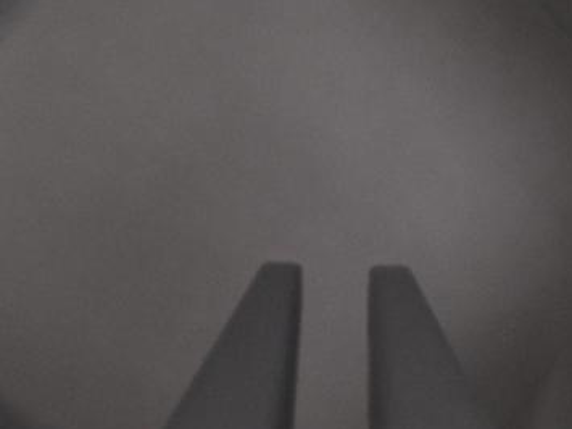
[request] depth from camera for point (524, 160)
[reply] around 250 mm
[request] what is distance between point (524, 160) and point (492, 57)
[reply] around 35 mm
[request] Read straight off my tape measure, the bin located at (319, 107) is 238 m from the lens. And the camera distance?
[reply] I think there's been a mix-up: it looks like 238 mm, not 238 m.
